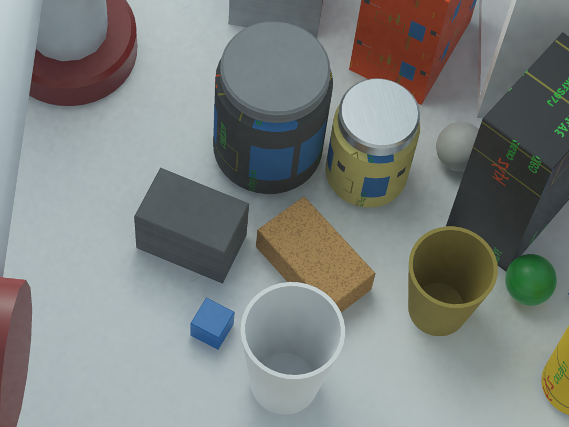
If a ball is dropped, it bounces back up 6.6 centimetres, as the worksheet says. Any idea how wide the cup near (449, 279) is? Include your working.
Distance ~ 110.4 cm
Opposite edges: (408, 281), (495, 281)
Size in pixels = 495 - 408 = 87 px
Focal length ~ 1520 px
Physical size = distance * size in pixels / focal length = 110.4 * 87 / 1520 = 6.3 cm
